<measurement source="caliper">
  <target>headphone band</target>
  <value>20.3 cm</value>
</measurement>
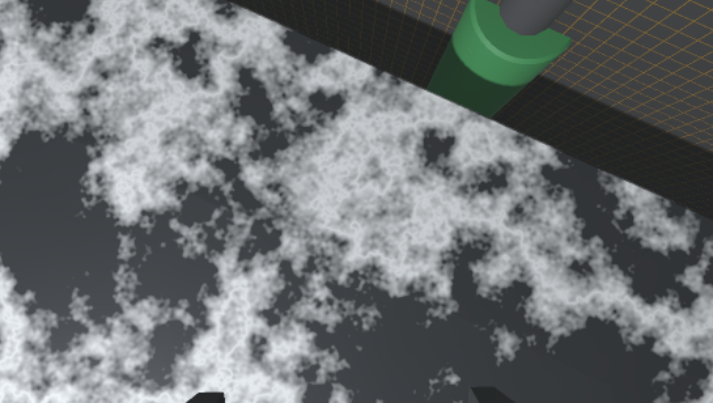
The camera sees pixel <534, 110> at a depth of 51.9 cm.
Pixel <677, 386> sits 36.6 cm from the camera.
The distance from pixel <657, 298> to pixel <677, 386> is 7 cm.
